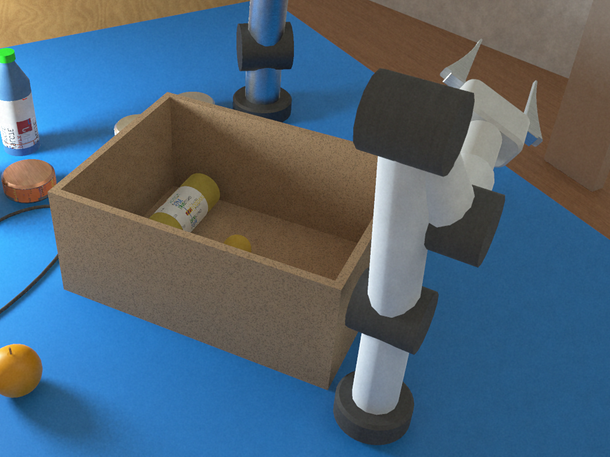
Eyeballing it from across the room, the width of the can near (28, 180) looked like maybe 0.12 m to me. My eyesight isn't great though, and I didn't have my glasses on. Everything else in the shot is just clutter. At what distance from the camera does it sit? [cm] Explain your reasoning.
Physical span ≈ 8.2 cm
Edge pixels: (3, 185), (55, 176)
Apparent span = √((55 − 3)² + (185 − 176)²) = 53 px
Focal length ≈ 780 px
Depth = focal length × physical span ÷ apparent span = 780 × 8.2 ÷ 53 = 120.7 cm
